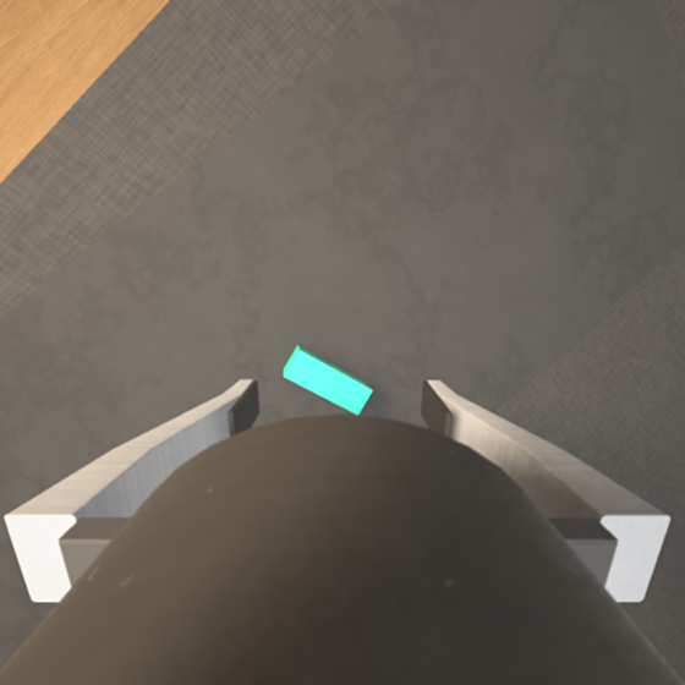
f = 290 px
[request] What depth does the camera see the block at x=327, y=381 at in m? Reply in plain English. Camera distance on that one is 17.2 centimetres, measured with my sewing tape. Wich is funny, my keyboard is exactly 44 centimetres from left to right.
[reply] Depth: 0.172 m.
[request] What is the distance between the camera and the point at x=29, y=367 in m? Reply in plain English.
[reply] 0.155 m from the camera.
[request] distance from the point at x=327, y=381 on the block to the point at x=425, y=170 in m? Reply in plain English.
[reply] I get 0.144 m.
